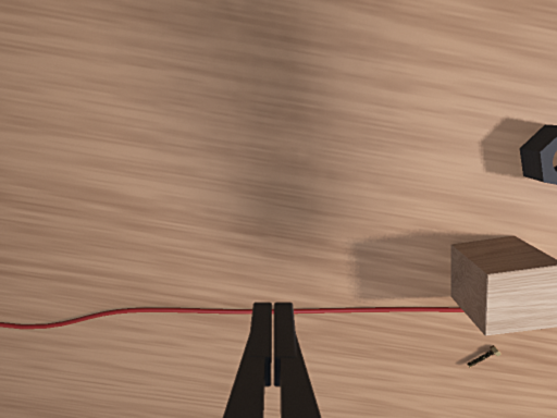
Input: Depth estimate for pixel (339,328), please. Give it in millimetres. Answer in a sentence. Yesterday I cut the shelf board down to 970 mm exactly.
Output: It's roughly 286 mm from the lens.
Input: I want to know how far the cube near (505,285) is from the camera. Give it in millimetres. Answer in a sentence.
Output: That's 215 mm.
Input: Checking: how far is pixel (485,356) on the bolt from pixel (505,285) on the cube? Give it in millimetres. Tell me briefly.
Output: Roughly 113 mm in a straight line.
